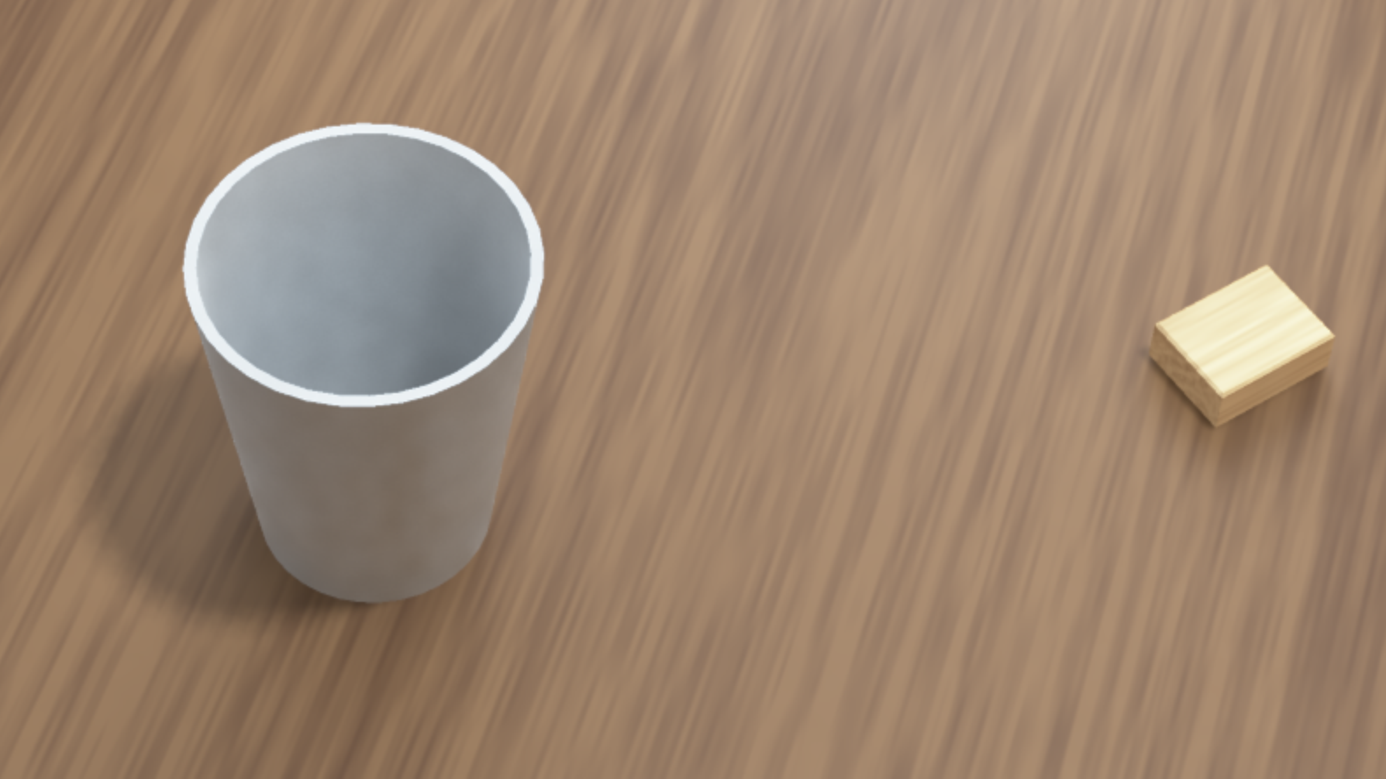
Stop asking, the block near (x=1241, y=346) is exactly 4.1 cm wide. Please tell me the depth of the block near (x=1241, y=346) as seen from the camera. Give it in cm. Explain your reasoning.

Physical size ≈ 4.1 cm (your figure)
Opposite edges: (1174, 382), (1306, 309)
Apparent size = sqrt((1306 - 1174)^2 + (382 - 309)^2) = 151 px
Focal length ≈ 3920 px
Depth = focal length * physical size / apparent size = 3920 * 4.1 / 151 = 106.4 cm
